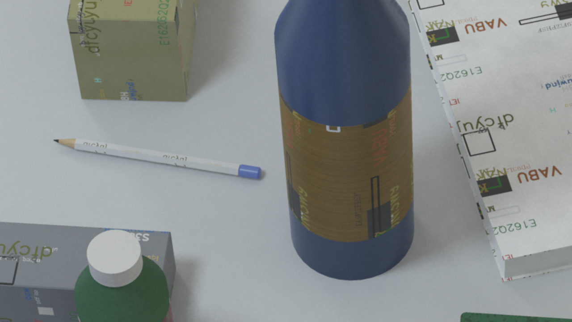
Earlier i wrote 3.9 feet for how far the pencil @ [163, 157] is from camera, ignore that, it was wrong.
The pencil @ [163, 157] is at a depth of 5.3 feet.
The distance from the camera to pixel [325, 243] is 5 feet.
